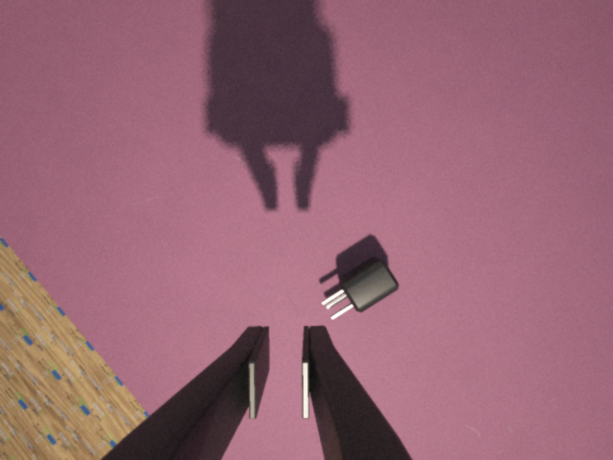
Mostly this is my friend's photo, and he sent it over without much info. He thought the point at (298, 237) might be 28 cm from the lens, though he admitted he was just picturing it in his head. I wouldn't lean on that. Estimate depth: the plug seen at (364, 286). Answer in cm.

Approx. 23.5 cm

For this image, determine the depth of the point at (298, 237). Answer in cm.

Approx. 27.5 cm

